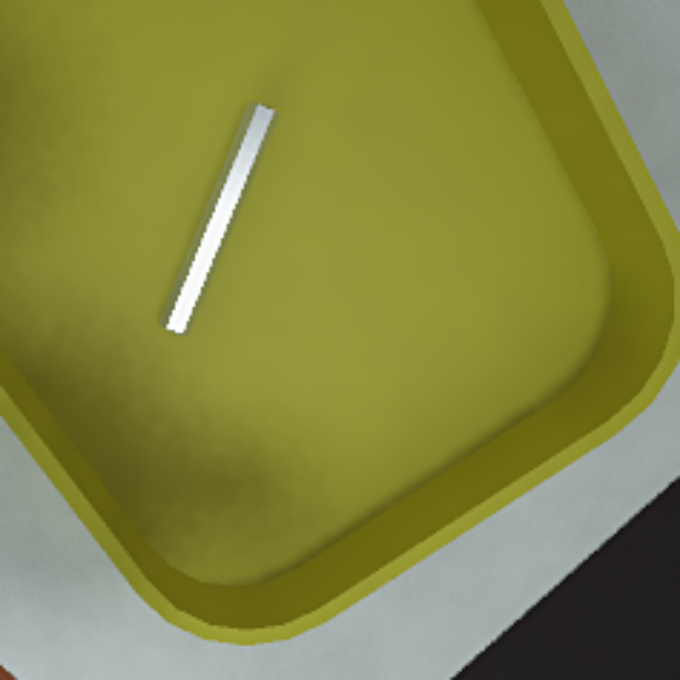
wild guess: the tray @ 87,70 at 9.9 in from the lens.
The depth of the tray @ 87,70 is 9.8 in.
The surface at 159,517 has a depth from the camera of 10.5 in.
